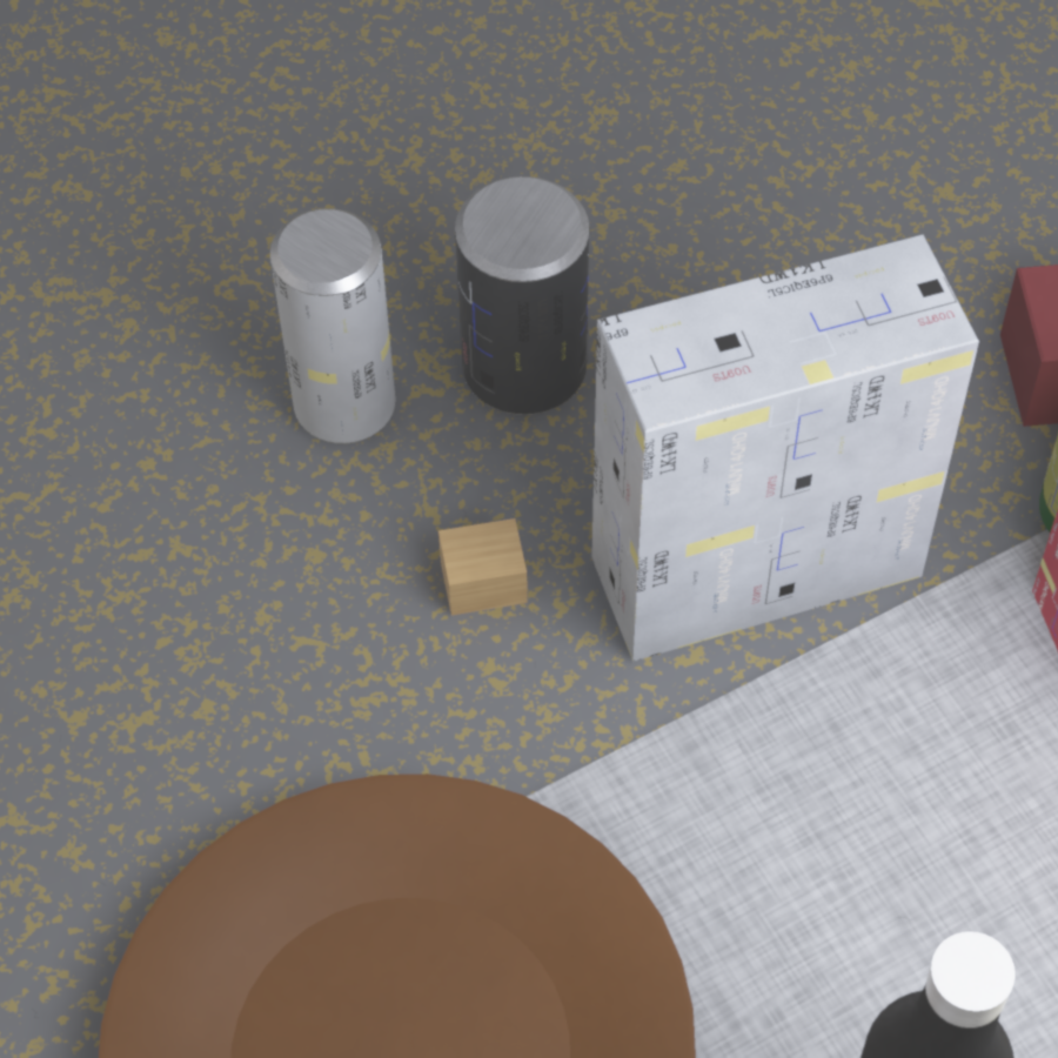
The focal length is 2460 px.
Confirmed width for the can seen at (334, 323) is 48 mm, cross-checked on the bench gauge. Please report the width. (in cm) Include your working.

Actual span ~ 4.8 cm (as stated)
There's nothing to calculate: the width is 4.8 cm.
